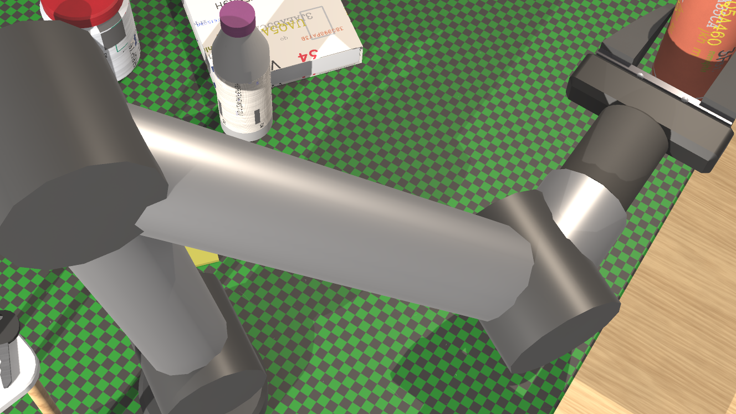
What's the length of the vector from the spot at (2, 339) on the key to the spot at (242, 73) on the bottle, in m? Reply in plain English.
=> Estimated: 0.366 metres.
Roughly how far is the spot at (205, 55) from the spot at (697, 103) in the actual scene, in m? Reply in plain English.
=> That's roughly 0.511 metres.
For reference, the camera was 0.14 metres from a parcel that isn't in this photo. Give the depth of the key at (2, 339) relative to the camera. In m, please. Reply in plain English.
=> 0.579 metres or so.
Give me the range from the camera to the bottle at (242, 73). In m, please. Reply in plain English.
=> It's about 0.872 metres away.
